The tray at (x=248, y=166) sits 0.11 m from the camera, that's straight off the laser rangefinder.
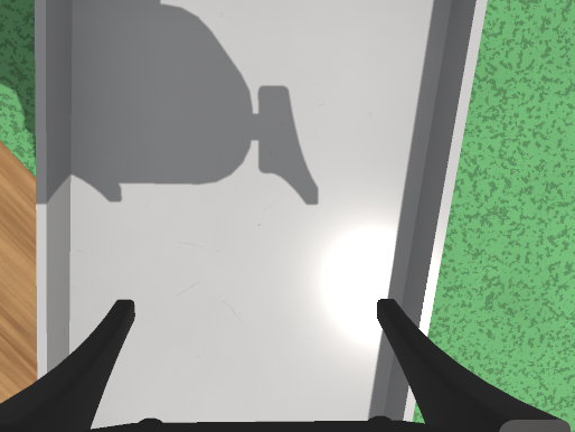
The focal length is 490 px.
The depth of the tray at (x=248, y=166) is 0.11 m.
